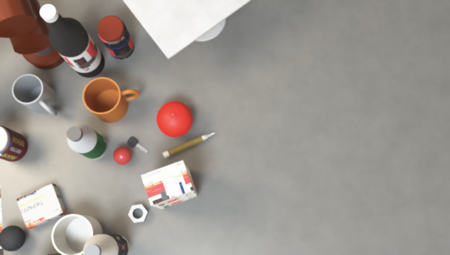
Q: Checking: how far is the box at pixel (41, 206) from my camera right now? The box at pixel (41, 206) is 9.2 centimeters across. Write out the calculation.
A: Physical size ≈ 9.2 cm (as stated)
Edges: (22, 214), (60, 197)
Size in the image = √((60 − 22)² + (214 − 197)²) = 42 px
Focal length ≈ 520 px
Depth = focal length × physical size ÷ size in the image = 520 × 9.2 ÷ 42 = 113.9 cm
